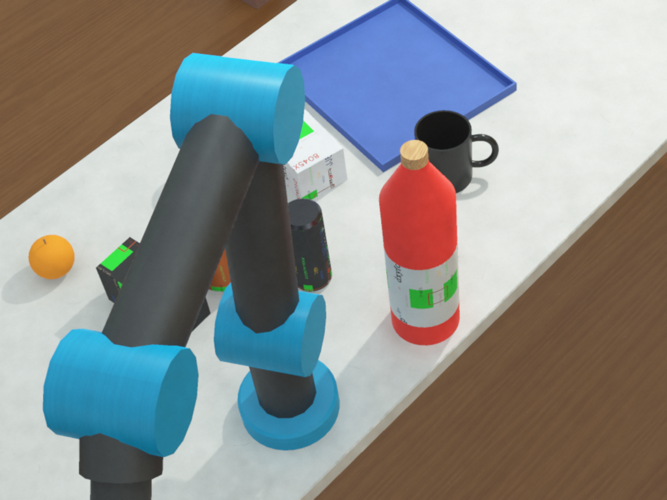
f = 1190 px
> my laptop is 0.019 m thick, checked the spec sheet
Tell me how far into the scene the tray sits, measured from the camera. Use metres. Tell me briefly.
Around 1.82 m.
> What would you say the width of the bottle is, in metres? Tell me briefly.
Probably around 0.08 m.
